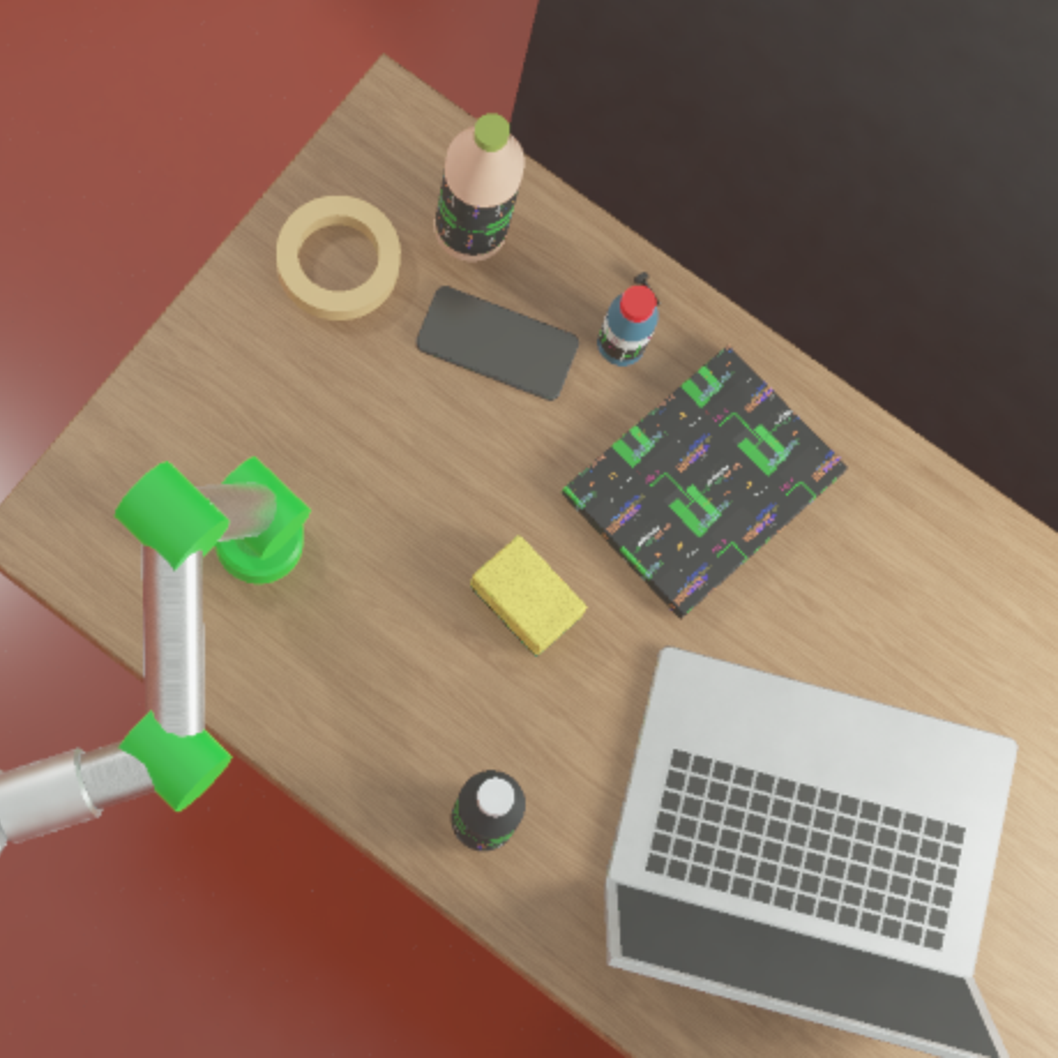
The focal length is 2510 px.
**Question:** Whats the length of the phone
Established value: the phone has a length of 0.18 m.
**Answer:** 0.18 m

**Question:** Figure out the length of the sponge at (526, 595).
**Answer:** 0.12 m

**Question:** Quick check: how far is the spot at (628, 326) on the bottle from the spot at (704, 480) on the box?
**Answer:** 0.21 m

